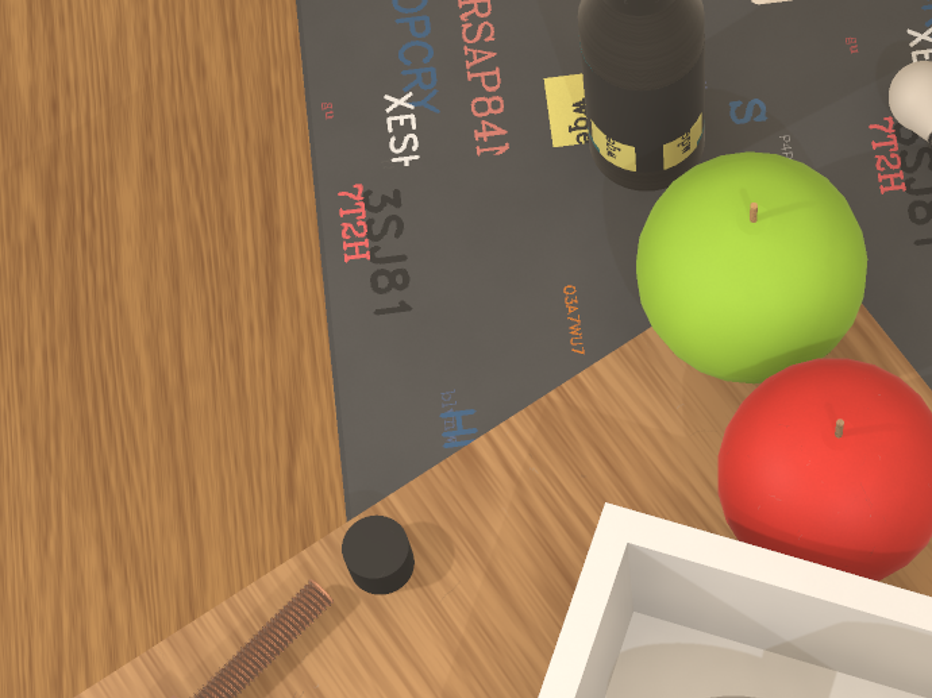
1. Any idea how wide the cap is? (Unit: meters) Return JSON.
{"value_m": 0.023}
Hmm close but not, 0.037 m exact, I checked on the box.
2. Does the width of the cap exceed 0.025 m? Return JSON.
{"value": true}
